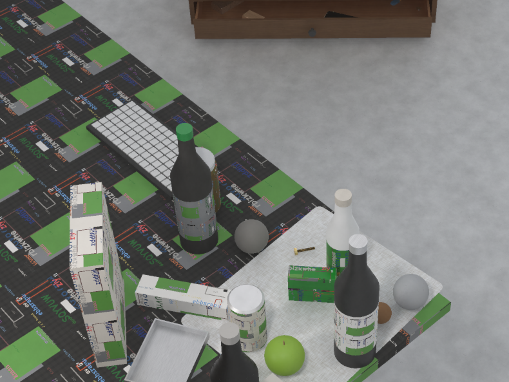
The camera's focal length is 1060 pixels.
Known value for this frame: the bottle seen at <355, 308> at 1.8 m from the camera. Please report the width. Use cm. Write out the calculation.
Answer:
Distance from the camera ≈ 180.0 cm (from the question)
Endpoints: (333, 300), (378, 302)
Size in pixels = √((378 − 333)² + (302 − 300)²) = 45 px
Real size = distance from the camera × size in pixels ÷ focal length = 180.0 × 45 ÷ 1060 = 7.6 cm
